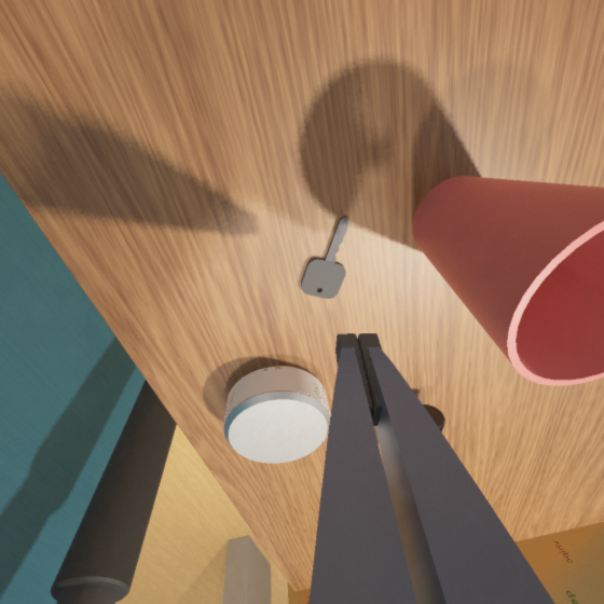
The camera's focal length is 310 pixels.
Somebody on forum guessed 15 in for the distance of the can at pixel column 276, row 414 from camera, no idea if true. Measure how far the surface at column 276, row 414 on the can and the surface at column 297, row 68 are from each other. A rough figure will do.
The straight-line distance between the surface at column 276, row 414 on the can and the surface at column 297, row 68 is 8 in.

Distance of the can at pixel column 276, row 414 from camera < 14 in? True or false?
True

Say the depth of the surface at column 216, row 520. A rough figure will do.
The surface at column 216, row 520 sits 81 in from the camera.

